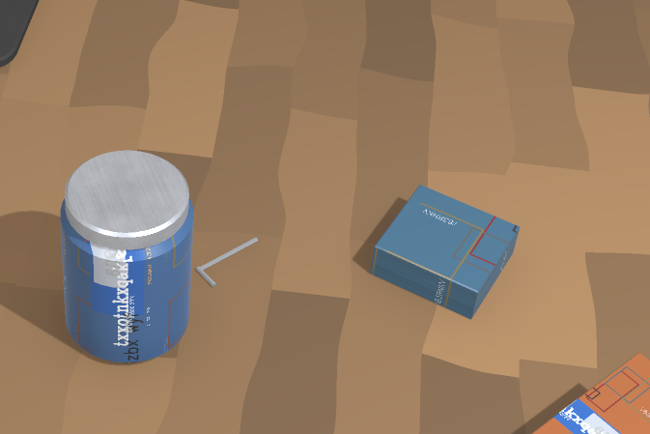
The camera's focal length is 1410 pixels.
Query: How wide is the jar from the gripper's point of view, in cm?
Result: about 8.2 centimetres
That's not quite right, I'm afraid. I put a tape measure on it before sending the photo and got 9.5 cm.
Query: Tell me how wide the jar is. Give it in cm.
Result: 9.5 centimetres
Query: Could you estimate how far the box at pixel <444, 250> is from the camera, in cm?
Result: about 113.9 centimetres
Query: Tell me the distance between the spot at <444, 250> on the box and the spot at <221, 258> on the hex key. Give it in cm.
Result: about 18.2 centimetres
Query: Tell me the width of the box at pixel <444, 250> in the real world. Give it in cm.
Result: about 9.5 centimetres
